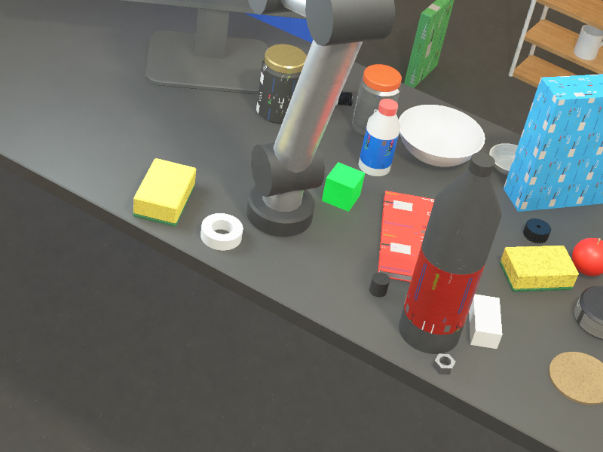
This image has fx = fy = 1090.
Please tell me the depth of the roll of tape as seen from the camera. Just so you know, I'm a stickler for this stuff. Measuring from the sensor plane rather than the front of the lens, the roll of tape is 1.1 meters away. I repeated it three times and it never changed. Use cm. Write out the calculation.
Distance = 110.0 cm (given)
So the depth is 110.0 cm.
